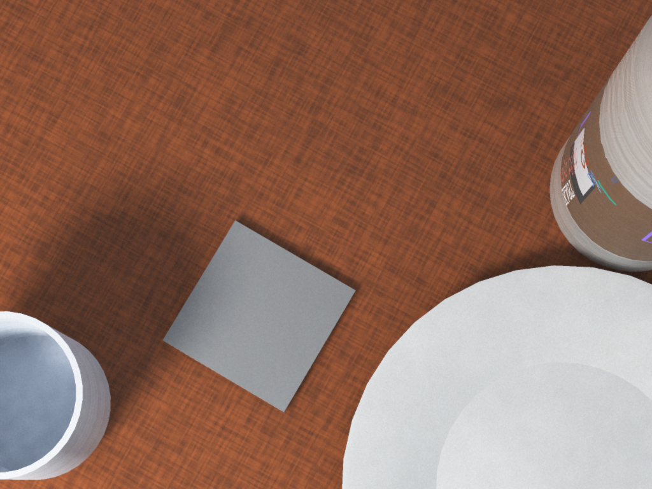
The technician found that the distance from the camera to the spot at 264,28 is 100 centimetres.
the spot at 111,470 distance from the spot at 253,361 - 11.2 centimetres
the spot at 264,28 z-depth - 100 centimetres
